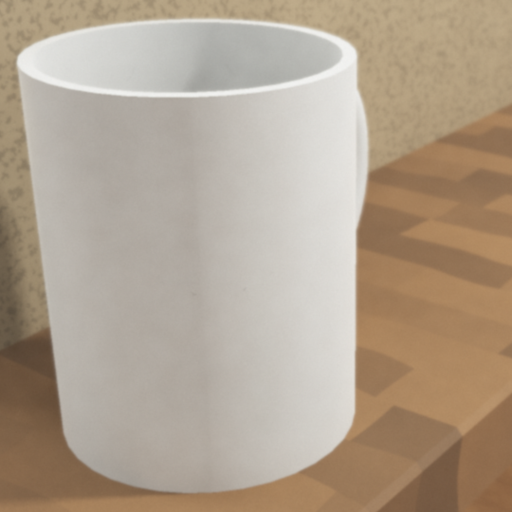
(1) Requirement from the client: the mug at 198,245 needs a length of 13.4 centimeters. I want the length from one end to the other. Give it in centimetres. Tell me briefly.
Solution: close to 12.2 centimeters
